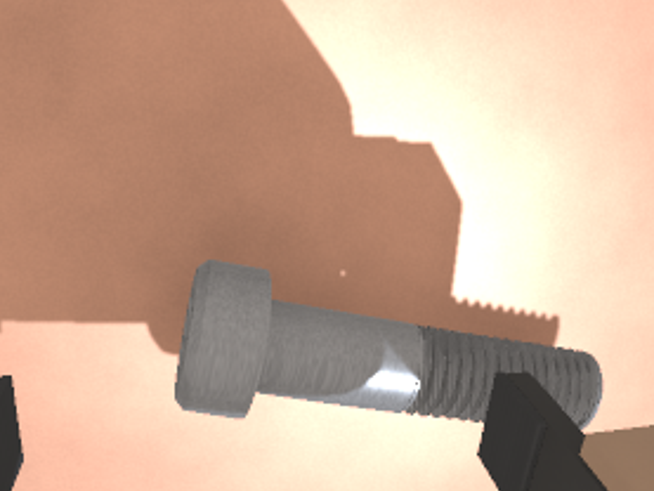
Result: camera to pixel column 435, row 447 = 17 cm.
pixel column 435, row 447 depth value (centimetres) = 17
